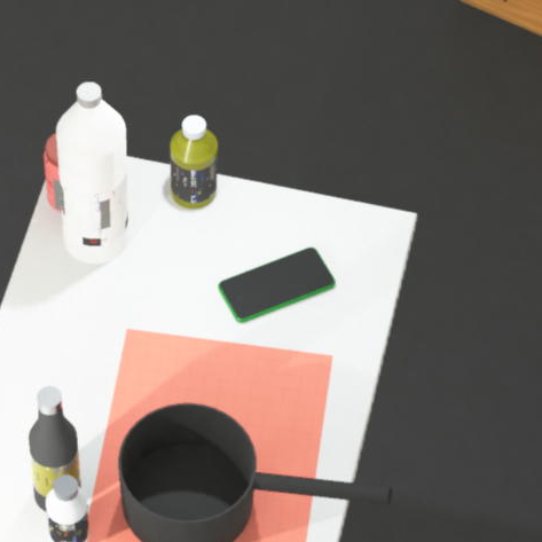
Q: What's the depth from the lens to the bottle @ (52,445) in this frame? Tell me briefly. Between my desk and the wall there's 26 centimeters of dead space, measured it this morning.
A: 289 centimeters, roughly.
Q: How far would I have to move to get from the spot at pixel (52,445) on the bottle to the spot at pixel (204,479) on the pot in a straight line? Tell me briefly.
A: Somewhere around 24 centimeters.
